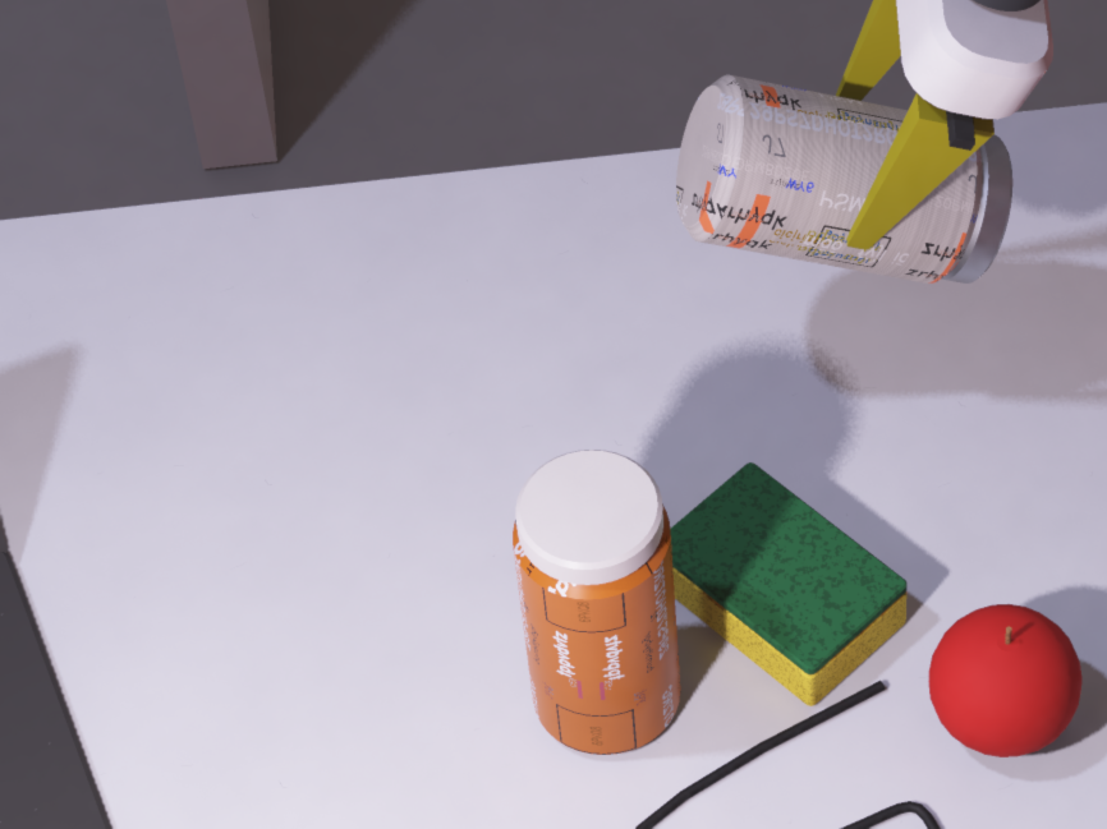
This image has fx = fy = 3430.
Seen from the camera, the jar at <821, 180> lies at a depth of 1.51 m.
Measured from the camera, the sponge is 1.53 m away.
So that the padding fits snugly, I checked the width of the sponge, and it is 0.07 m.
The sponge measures 0.07 m across.
